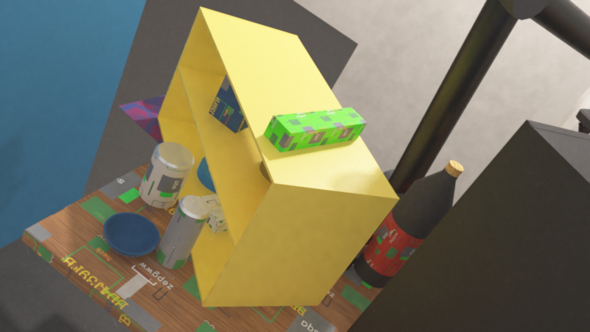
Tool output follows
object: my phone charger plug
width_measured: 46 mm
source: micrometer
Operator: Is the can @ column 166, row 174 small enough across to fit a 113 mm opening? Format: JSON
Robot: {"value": true}
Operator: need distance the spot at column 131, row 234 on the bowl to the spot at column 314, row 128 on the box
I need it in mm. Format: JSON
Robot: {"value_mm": 374}
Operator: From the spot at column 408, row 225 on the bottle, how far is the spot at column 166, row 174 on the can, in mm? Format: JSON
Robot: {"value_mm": 464}
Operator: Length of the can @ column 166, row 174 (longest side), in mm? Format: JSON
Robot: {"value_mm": 125}
